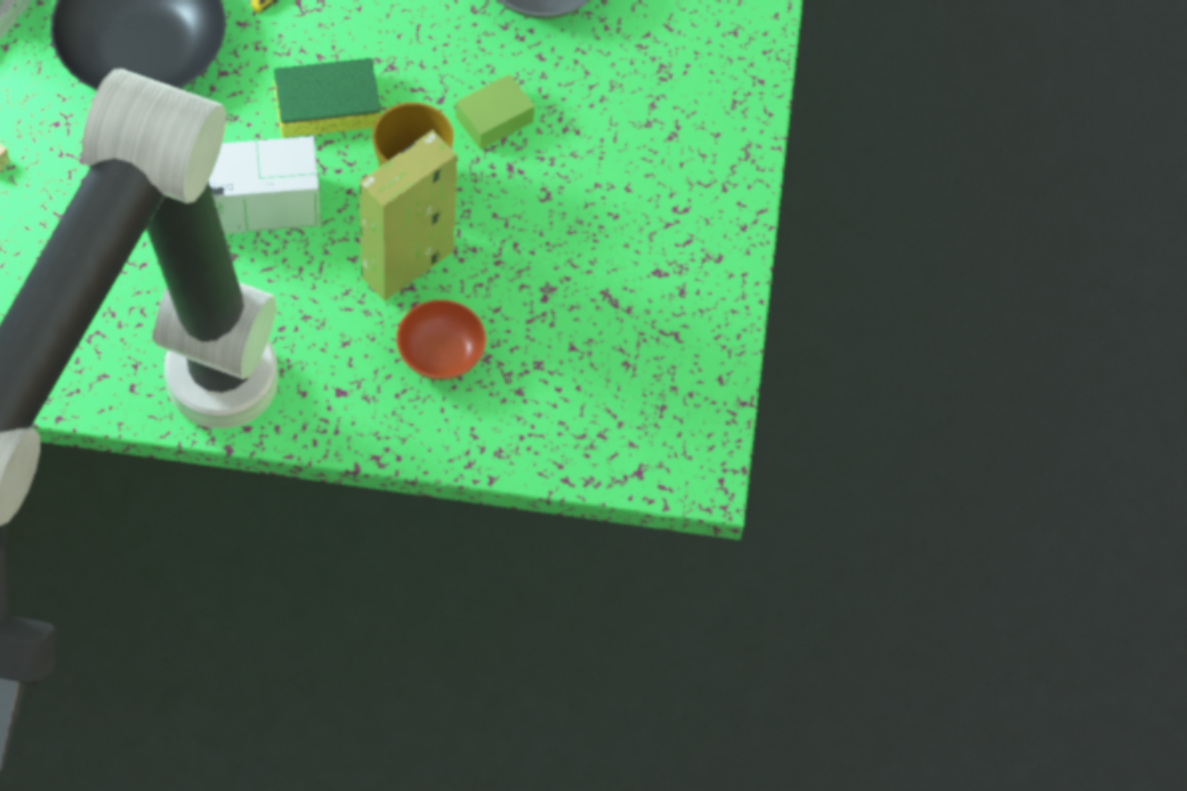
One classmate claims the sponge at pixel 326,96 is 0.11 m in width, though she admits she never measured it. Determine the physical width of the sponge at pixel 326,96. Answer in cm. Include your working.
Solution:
Distance from the camera ≈ 280.5 cm
Endpoints: (276, 103), (378, 91)
Apparent size = √((378 - 276)² + (103 - 91)²) = 103 px
Focal length ≈ 2780 px
True size = distance from the camera × apparent size / focal length = 280.5 × 103 / 2780 = 10.4 cm
